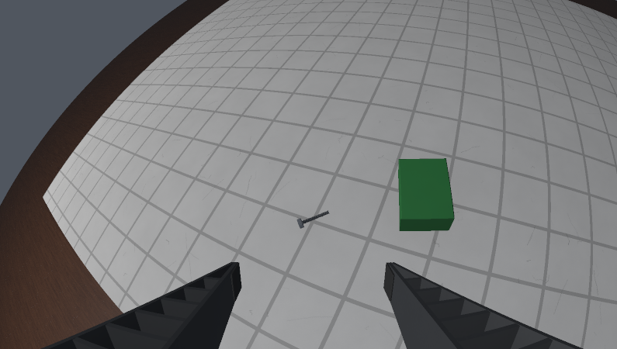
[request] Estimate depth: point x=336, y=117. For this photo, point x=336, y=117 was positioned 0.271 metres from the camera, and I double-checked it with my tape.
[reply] 0.271 metres.
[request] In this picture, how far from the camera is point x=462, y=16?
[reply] 0.345 metres.
